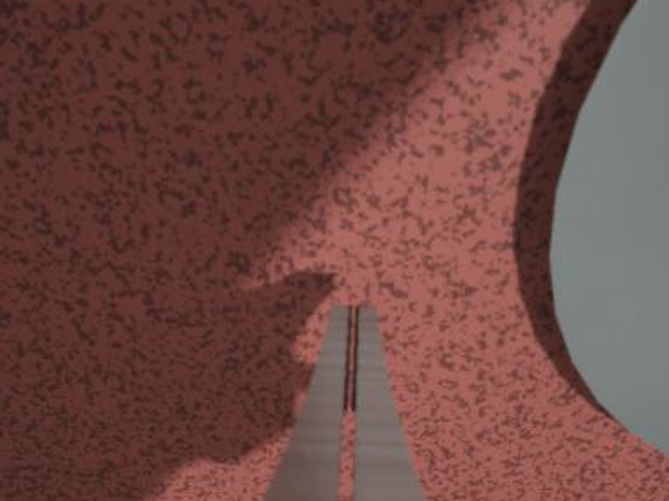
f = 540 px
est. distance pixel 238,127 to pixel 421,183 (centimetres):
4.8
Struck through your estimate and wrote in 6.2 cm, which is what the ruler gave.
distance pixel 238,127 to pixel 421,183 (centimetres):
6.2
